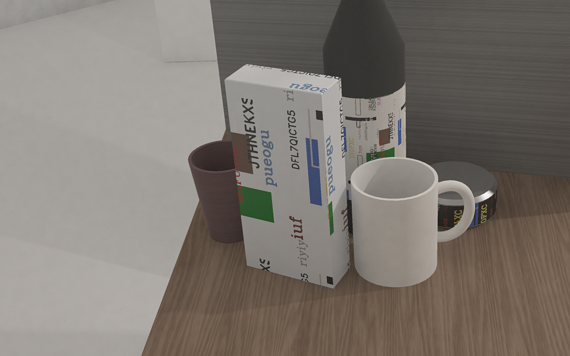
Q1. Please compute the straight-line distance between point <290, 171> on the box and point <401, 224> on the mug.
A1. Approximately 10.6cm.

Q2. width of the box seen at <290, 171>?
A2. Something like 9.9cm.

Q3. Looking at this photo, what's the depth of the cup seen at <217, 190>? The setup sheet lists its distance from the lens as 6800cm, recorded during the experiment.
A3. It looks closer to 82cm, so I'd double-check that 6800cm.

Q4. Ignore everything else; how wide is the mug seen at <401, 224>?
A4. Close to 11.4cm.

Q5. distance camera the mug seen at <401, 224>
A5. Approximately 74.3cm.

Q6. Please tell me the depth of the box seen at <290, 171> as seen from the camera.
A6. I'd estimate 74cm.

